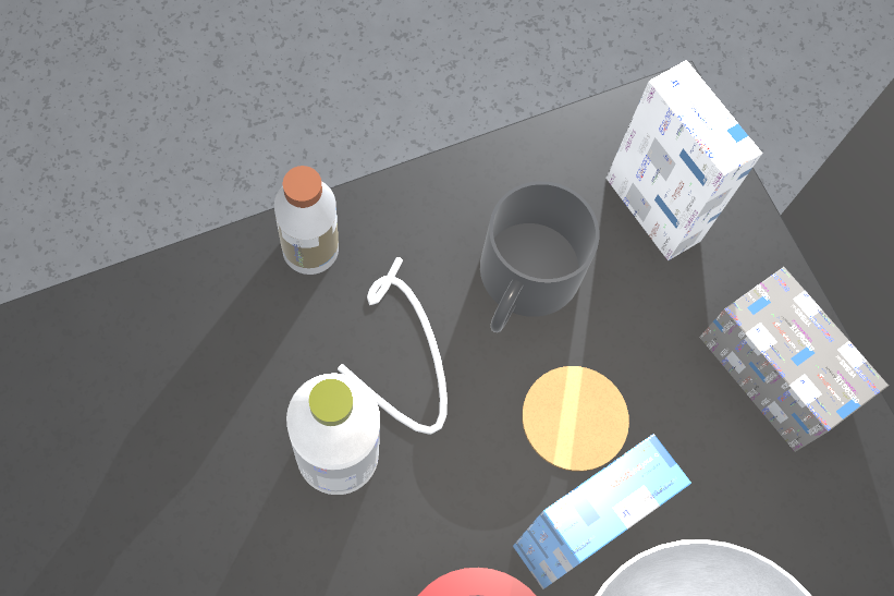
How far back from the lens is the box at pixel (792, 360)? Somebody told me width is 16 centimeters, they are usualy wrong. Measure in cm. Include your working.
True span ≈ 11.8 cm
Opposite edges: (741, 297), (842, 420)
Span in the image = √((842 - 741)² + (420 - 297)²) = 159 px
Focal length ≈ 1150 px
Distance from the camera = focal length · true span / span in the image = 1150 · 11.8 / 159 = 85.3 cm
